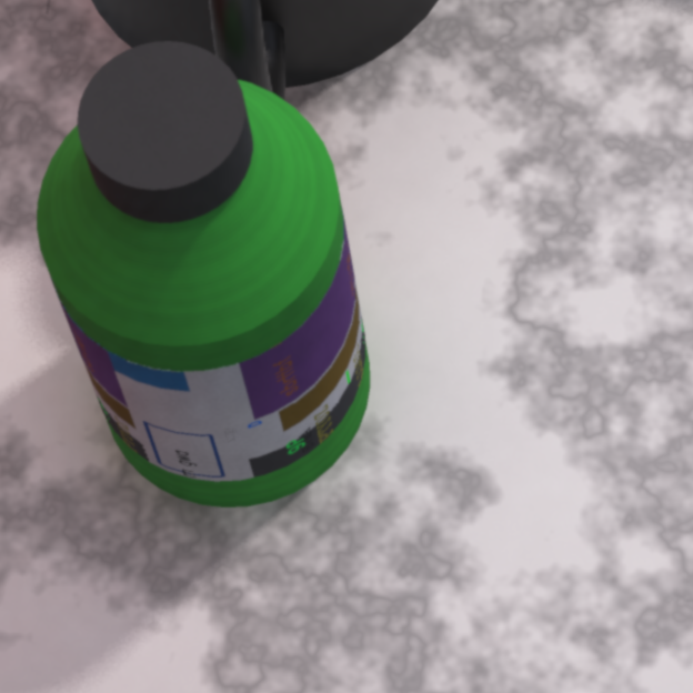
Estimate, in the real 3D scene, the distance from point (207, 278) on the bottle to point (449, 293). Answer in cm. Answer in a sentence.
A straight line from point (207, 278) on the bottle to point (449, 293) would be 10.8cm long.
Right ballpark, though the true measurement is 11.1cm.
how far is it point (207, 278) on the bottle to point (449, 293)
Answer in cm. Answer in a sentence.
Between point (207, 278) on the bottle and point (449, 293), the distance is 11.1cm.
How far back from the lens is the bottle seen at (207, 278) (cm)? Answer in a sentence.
Seen from the camera, the bottle seen at (207, 278) lies at a depth of 54.8cm.
